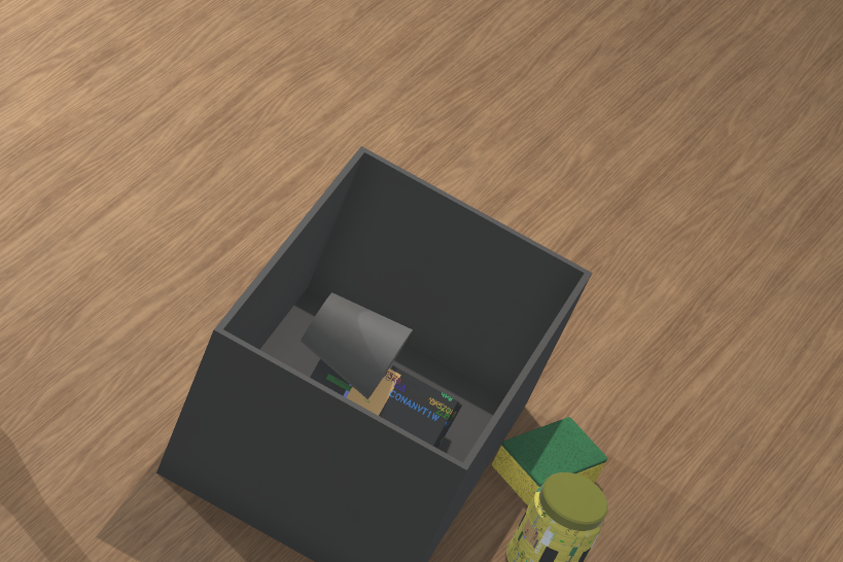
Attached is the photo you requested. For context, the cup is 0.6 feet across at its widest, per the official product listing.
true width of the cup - 0.6 feet.
